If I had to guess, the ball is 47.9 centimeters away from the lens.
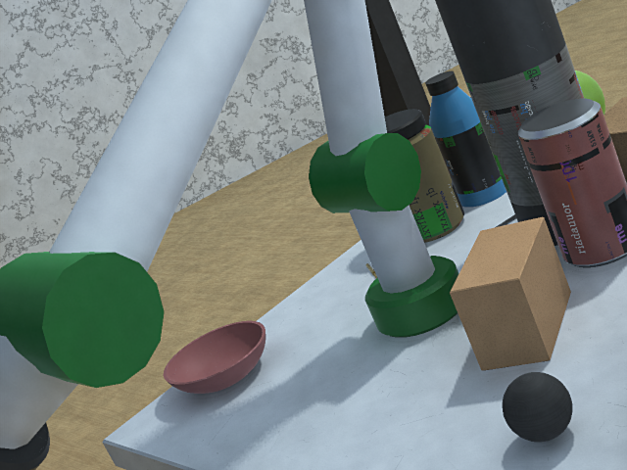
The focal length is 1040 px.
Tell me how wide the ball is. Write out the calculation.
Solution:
Depth ≈ 63.3 cm
Edges: (503, 406), (572, 406)
Apparent span = 572 - 503 = 69 px
Actual span = depth * apparent span / focal length = 63.3 * 69 / 1040 = 4.2 cm
